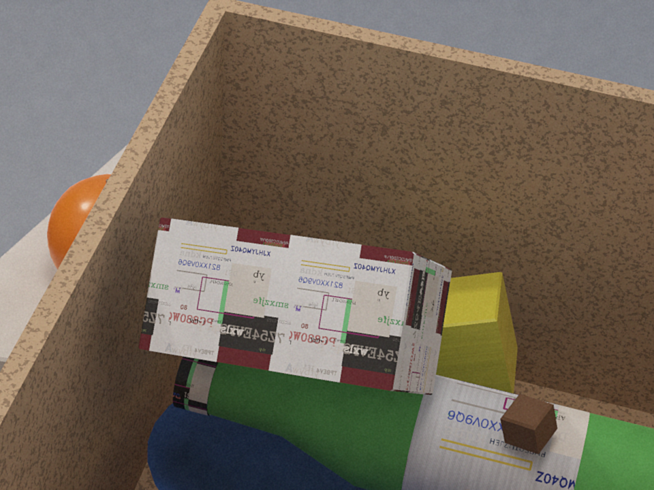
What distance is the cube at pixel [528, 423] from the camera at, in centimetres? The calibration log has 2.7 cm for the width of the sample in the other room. Depth: 70.1 cm.
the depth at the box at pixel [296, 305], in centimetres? Its depth is about 67.4 cm.
